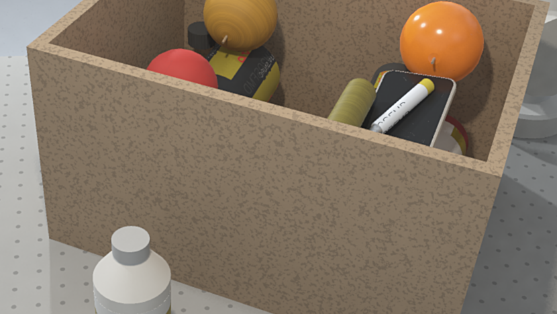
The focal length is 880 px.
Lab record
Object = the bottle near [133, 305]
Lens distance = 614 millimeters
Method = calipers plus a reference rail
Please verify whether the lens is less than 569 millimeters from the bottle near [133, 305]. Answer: No
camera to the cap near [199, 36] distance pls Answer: That's 845 millimeters.
